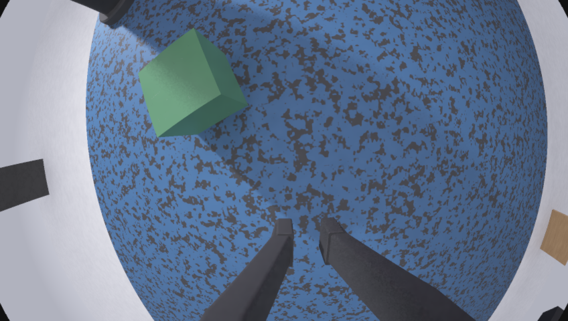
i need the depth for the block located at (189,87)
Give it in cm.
About 12 cm.
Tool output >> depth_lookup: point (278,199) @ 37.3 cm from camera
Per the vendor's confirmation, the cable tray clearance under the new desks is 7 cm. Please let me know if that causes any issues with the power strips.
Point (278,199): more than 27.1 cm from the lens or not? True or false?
True.
